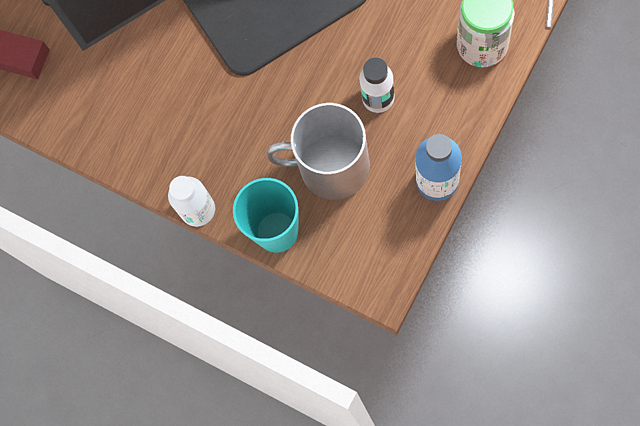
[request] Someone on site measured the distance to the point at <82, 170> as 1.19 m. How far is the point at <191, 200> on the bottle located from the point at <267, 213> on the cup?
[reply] 0.09 m
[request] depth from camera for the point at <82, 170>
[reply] 1.19 m
